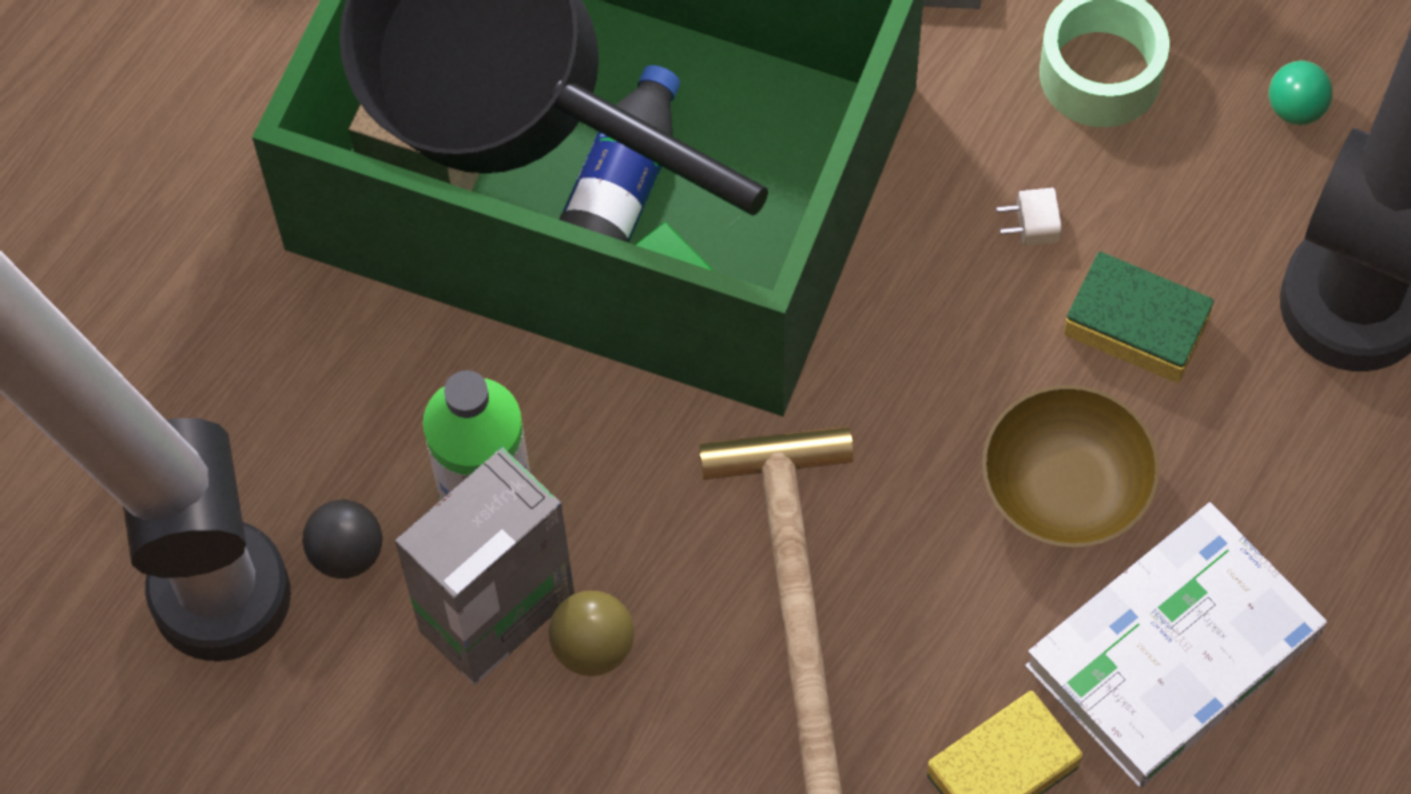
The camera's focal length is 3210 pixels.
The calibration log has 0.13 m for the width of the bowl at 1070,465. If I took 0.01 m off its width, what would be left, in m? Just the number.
0.12
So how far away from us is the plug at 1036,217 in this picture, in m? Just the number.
2.45
